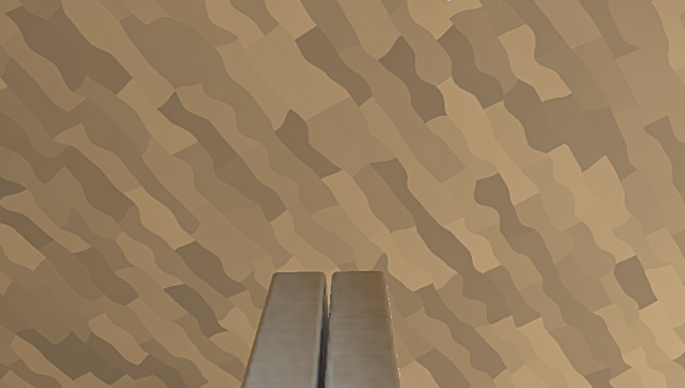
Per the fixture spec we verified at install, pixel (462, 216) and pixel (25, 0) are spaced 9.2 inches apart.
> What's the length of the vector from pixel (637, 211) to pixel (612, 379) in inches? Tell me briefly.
Straight line: 4.9 inches.
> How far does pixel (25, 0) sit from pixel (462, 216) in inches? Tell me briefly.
Straight line: 9.2 inches.
